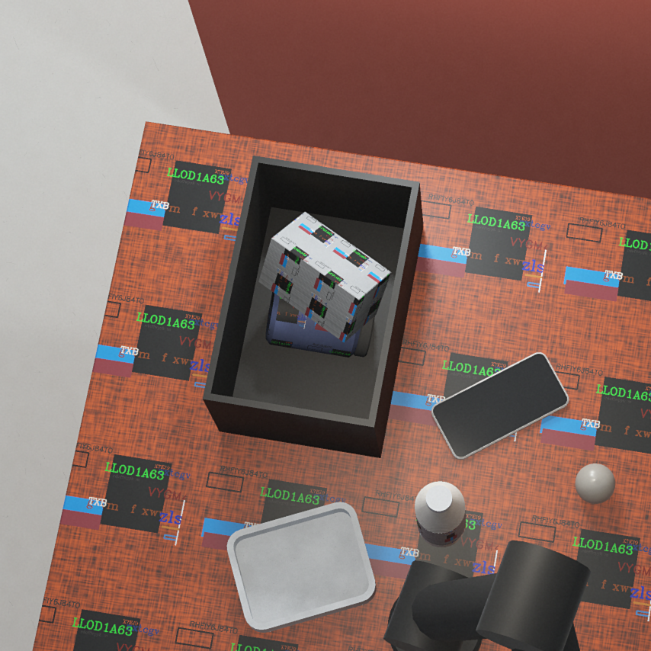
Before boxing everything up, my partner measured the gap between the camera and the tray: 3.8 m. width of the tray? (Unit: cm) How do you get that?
Distance ≈ 380.0 cm (your figure)
Opposite edges: (236, 585), (366, 548)
Size in the image = √((366 - 236)² + (585 - 548)²) = 135 px
Focal length ≈ 2290 px
Actual size = distance × size in the image / focal length = 380.0 × 135 / 2290 = 22.4 cm
